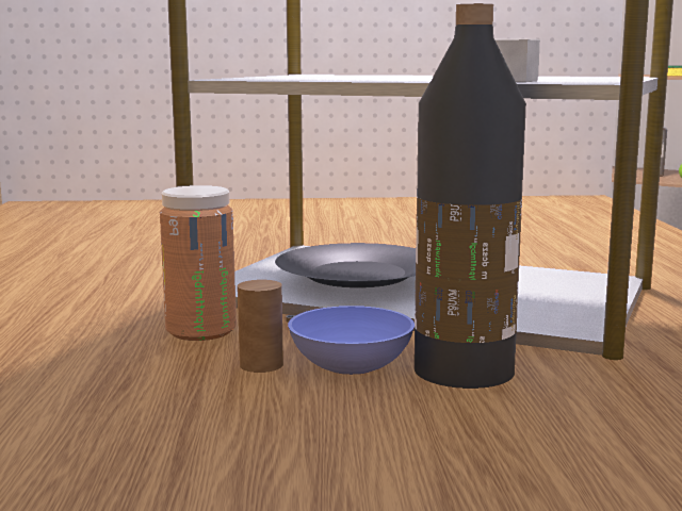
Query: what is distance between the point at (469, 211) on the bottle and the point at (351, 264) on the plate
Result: 40.7 centimeters
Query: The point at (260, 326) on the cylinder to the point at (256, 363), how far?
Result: 3.4 centimeters
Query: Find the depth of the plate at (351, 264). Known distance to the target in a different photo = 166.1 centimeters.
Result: 109.3 centimeters
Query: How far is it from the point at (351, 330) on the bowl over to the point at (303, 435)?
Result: 19.9 centimeters
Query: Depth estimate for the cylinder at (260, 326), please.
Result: 76.1 centimeters
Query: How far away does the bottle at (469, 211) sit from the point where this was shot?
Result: 69.9 centimeters
